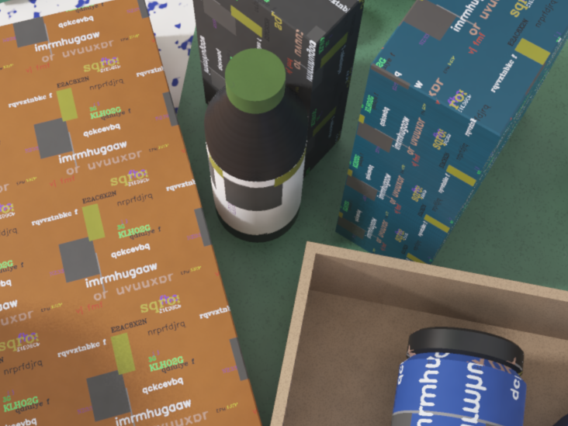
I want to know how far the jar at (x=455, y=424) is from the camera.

Roughly 0.467 meters.

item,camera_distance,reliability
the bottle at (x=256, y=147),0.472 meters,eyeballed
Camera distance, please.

Roughly 0.463 meters.

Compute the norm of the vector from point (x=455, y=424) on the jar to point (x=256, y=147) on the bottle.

Roughly 0.179 meters.

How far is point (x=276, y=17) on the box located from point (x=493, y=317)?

Roughly 0.231 meters.

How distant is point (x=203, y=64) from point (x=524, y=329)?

Roughly 0.263 meters.

